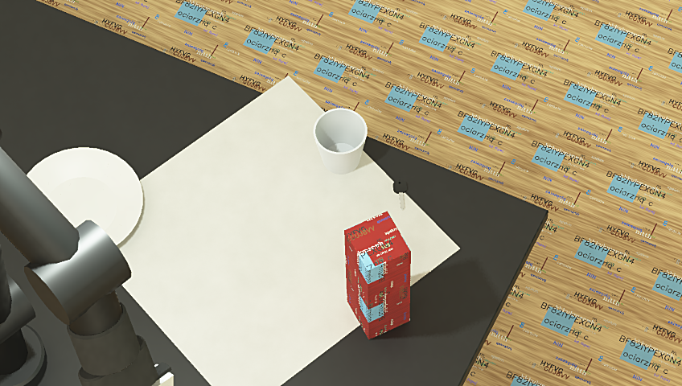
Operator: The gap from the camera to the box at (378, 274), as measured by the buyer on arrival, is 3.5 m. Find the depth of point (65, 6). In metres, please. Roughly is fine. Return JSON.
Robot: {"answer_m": 5}
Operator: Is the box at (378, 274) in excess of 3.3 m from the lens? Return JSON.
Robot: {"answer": true}
